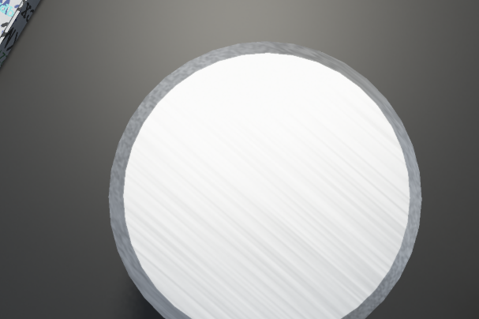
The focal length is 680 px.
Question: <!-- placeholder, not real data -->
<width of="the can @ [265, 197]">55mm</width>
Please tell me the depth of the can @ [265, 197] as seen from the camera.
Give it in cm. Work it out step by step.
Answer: Physical size ≈ 7.3 cm
Opposite edges: (155, 87), (375, 307)
Apparent size = √((375 − 155)² + (307 − 87)²) = 311 px
Depth = focal length × physical size / apparent size = 680 × 7.3 / 311 = 16.0 cm
